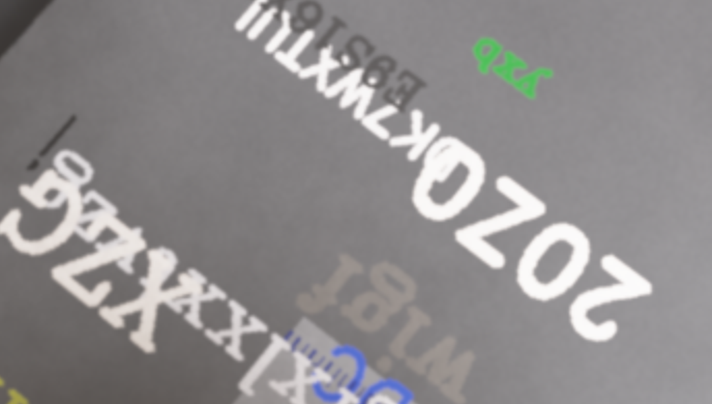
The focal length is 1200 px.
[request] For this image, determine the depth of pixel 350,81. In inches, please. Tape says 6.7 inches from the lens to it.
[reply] That's given as 6.7 inches.
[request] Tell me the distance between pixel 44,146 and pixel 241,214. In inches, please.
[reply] 1.1 inches
